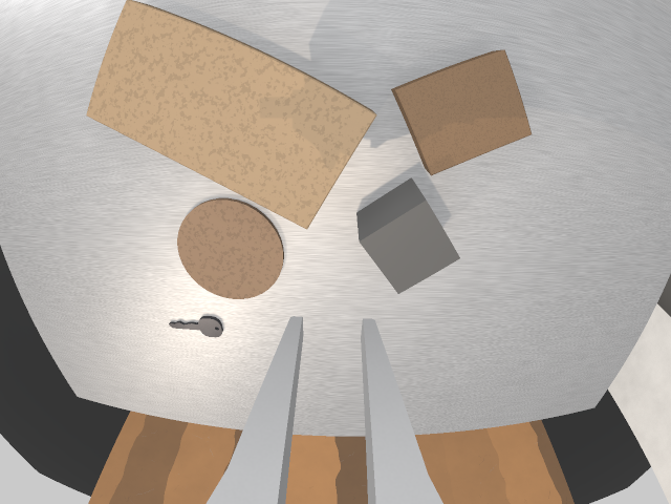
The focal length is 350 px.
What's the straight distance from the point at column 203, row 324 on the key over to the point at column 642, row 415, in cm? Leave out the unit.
57.8
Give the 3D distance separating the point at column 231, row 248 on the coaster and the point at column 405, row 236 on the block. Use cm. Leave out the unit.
13
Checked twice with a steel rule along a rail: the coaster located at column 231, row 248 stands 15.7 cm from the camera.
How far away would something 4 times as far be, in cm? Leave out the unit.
62.8
